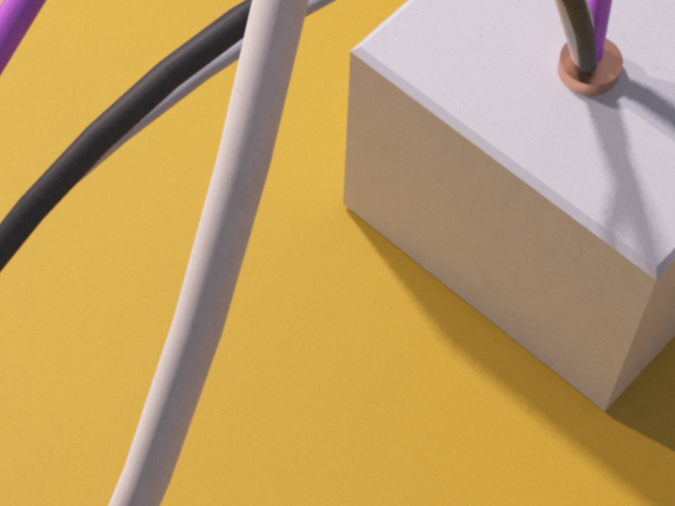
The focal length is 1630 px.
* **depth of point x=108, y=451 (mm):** 482
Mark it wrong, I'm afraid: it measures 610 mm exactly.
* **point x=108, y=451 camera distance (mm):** 610
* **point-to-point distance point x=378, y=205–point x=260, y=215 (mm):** 52
